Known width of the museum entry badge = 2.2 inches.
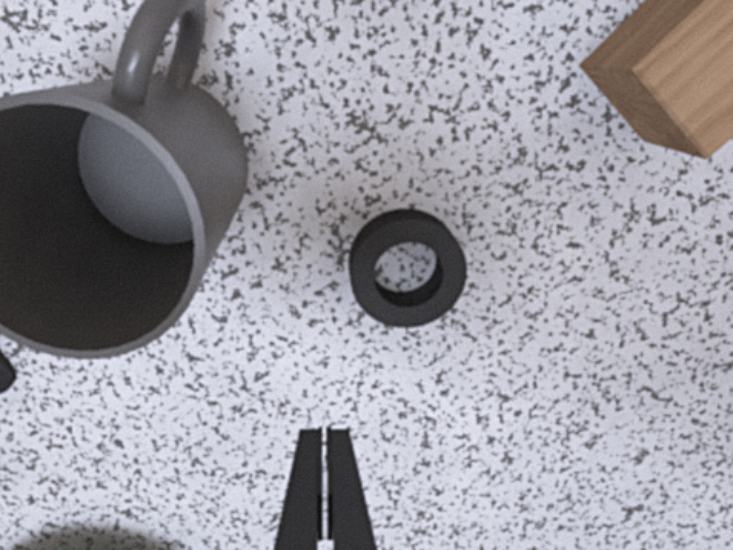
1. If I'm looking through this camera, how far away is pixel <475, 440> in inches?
approximately 13 inches
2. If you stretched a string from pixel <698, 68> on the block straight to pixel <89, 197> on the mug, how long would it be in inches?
approximately 10 inches
